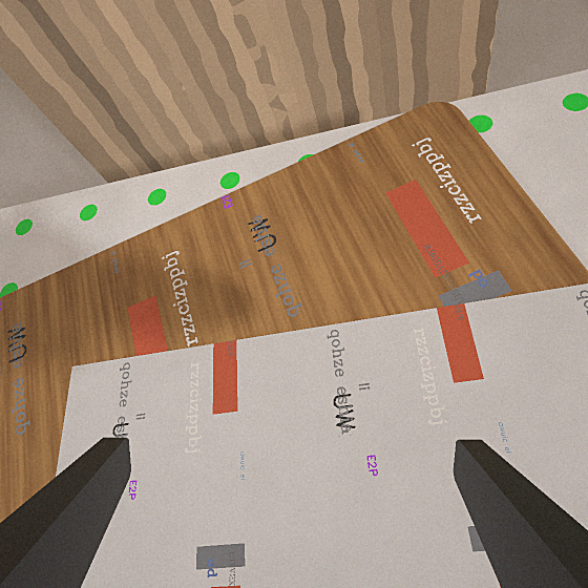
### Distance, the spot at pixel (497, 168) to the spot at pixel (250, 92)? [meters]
Roughly 0.414 metres in a straight line.

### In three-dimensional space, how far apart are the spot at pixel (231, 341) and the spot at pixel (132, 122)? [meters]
They're about 0.481 metres apart.

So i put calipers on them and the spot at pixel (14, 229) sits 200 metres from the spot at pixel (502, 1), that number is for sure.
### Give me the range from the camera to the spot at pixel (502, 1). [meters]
Roughly 1.541 metres.

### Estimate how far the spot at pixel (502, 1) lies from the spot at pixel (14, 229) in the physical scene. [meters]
200 metres can't be right. It looks like about 1.74 metres.

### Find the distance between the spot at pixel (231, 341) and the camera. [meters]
The depth is 0.27 metres.

